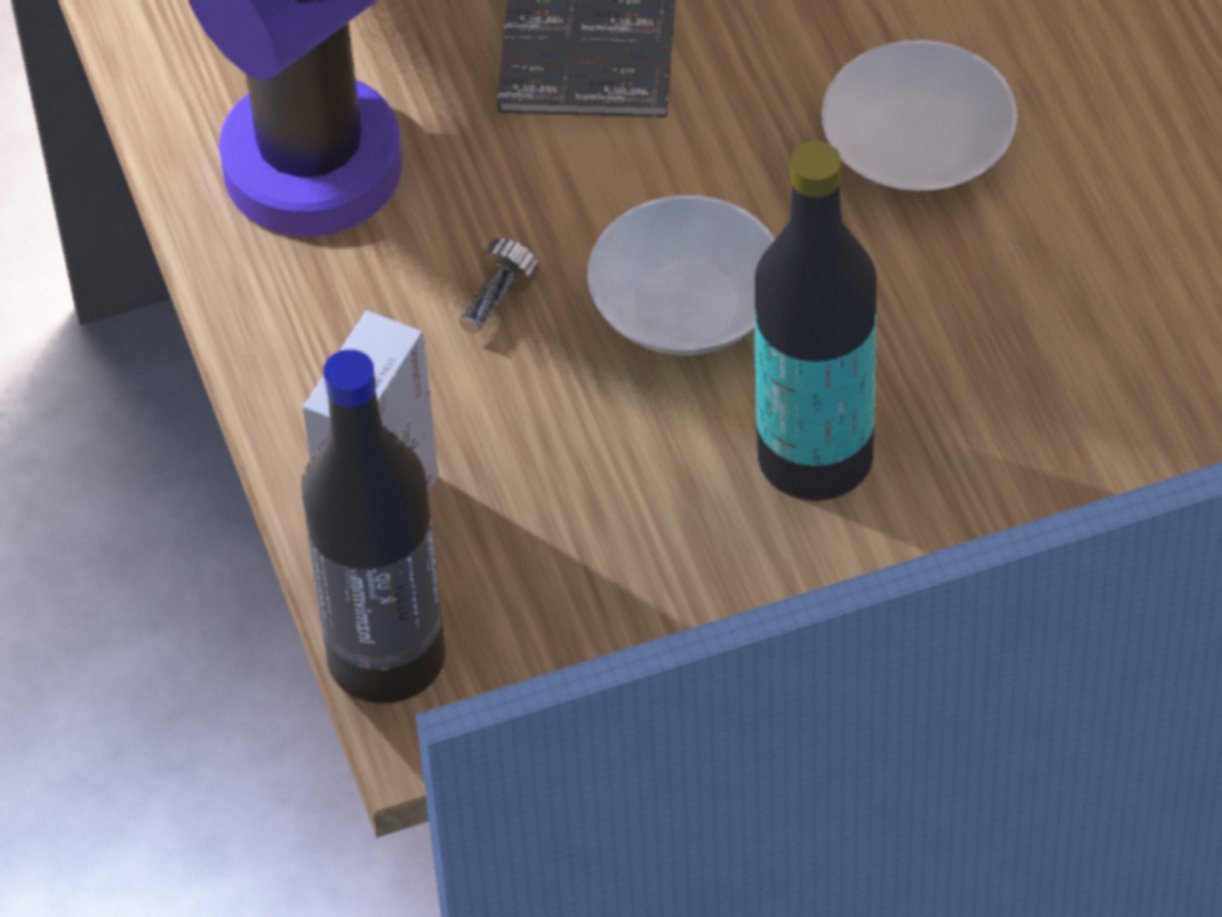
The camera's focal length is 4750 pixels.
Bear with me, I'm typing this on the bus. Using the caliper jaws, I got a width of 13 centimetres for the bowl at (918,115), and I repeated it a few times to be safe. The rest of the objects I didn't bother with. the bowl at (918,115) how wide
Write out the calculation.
Actual size = 13.0 cm (from the question)
Answer: 13.0 cm
